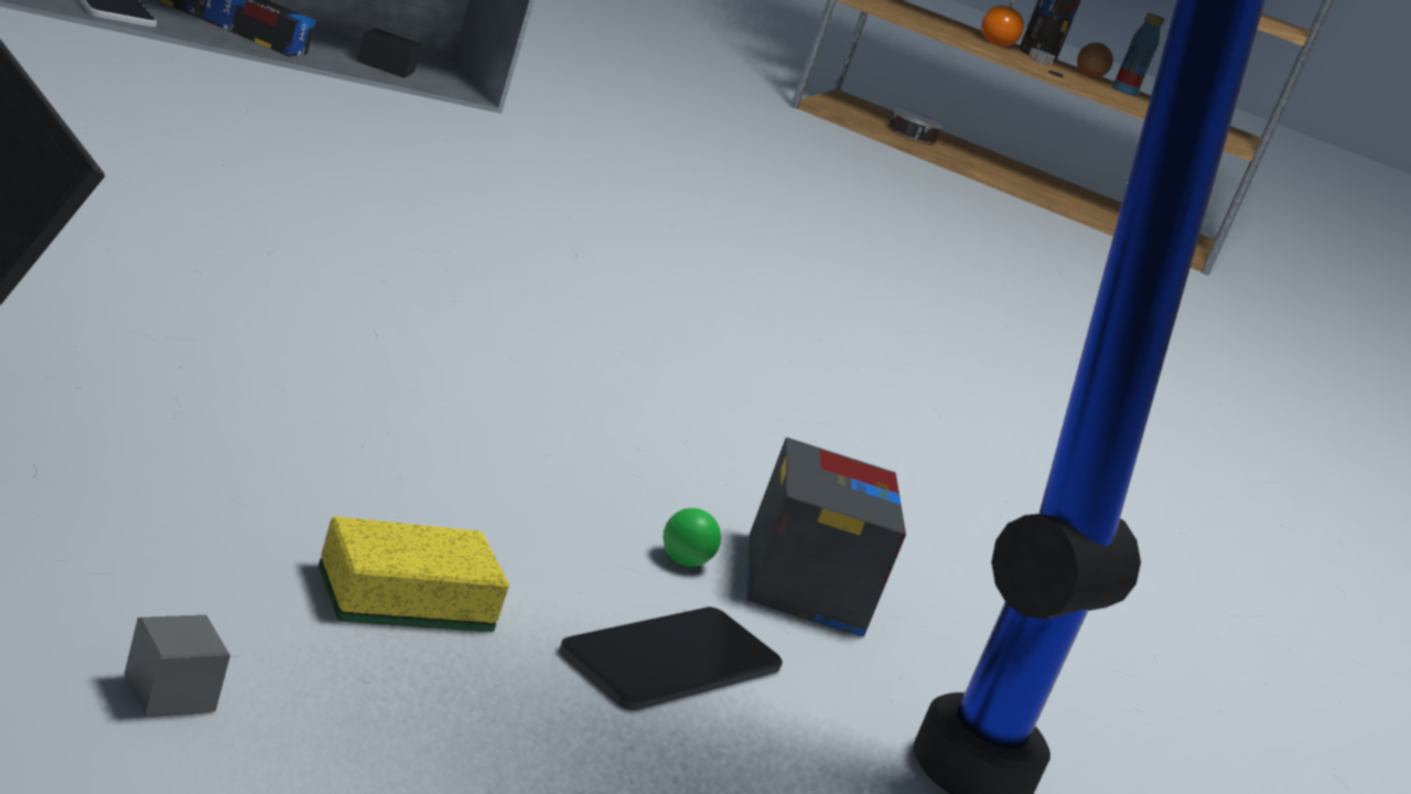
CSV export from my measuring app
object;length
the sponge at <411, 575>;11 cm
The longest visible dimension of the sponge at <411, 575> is 11 cm.
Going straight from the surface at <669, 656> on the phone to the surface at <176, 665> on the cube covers 31.3 cm.
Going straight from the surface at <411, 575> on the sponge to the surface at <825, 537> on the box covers 29.4 cm.
